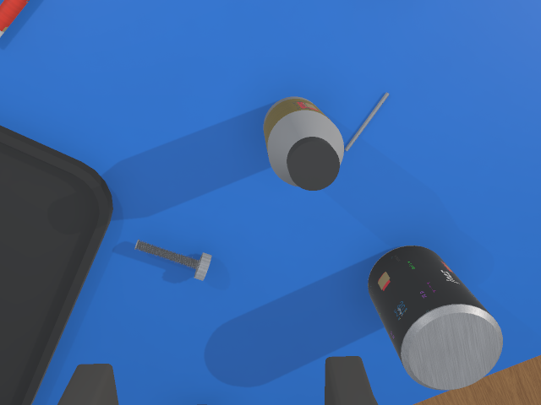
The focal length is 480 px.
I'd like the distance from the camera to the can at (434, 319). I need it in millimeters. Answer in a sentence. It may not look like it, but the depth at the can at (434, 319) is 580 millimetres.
The scene depth at the can at (434, 319) is 580 millimetres.
